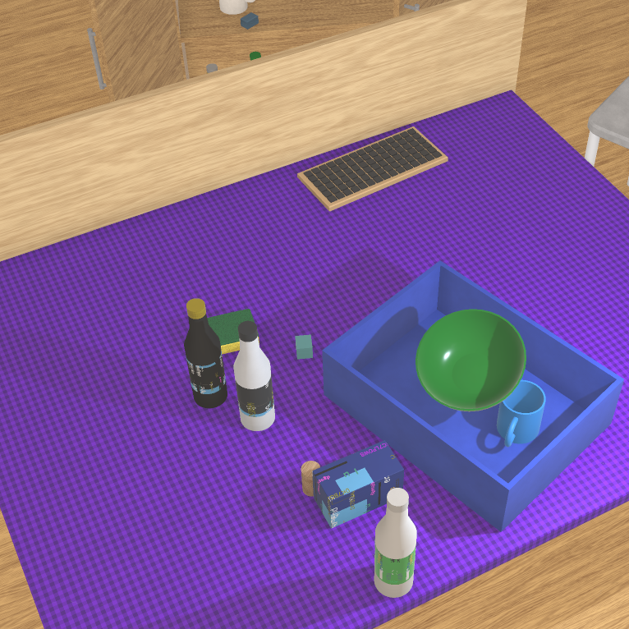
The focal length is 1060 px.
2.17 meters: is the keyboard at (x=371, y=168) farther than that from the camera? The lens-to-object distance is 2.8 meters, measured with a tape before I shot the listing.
Yes
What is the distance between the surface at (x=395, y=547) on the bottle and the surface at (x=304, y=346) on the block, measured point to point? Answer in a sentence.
Going straight from the surface at (x=395, y=547) on the bottle to the surface at (x=304, y=346) on the block covers 0.64 meters.
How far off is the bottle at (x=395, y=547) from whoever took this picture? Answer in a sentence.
Relative to the camera, the bottle at (x=395, y=547) sits at a depth of 1.85 meters.
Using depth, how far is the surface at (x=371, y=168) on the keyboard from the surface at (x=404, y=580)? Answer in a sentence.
The straight-line distance between the surface at (x=371, y=168) on the keyboard and the surface at (x=404, y=580) is 1.23 meters.
